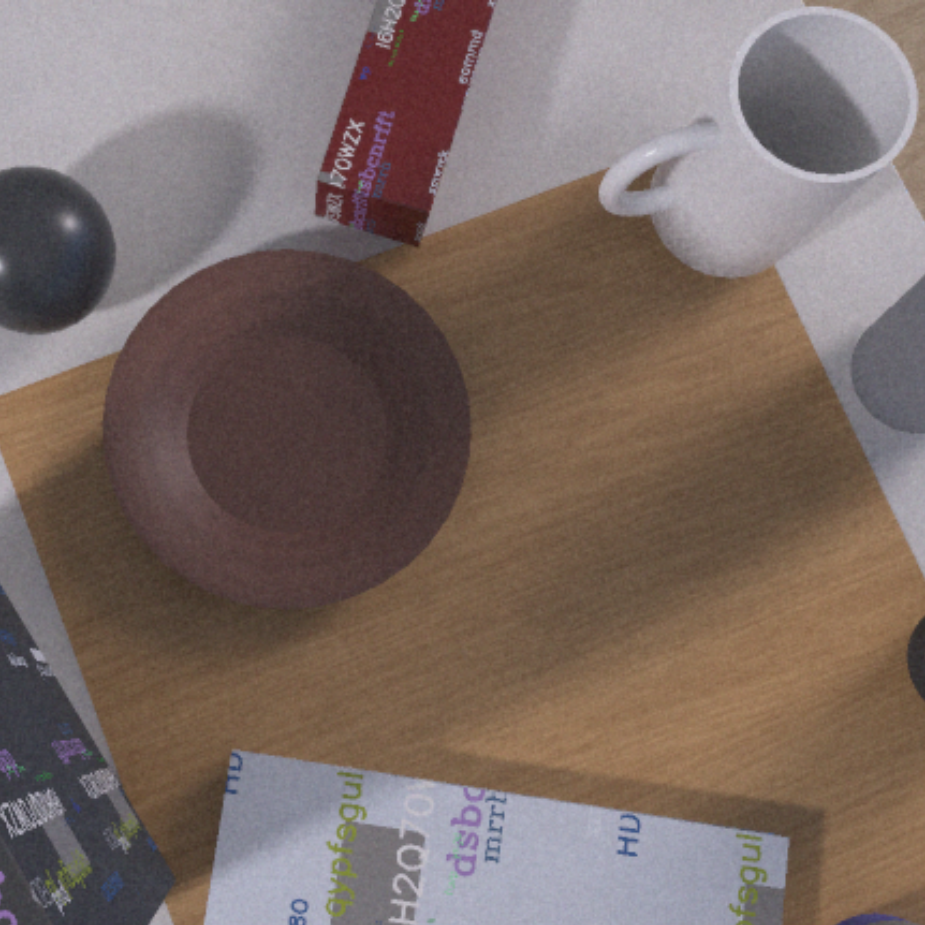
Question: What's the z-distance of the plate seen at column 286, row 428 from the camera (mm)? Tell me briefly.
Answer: About 497mm from the camera.

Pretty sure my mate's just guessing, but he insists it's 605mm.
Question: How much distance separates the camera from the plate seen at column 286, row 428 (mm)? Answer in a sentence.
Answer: The depth is 497mm.

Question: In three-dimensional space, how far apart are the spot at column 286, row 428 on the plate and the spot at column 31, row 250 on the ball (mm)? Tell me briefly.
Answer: Close to 126mm.

